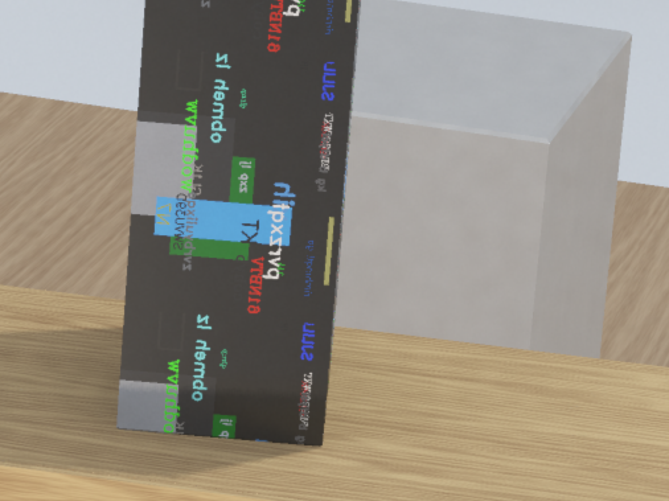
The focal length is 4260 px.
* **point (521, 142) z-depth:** 4.12 meters.
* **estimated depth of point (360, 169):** 4.16 meters.
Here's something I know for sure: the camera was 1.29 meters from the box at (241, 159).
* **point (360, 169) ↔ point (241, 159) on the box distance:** 2.86 meters.
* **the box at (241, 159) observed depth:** 1.29 meters.
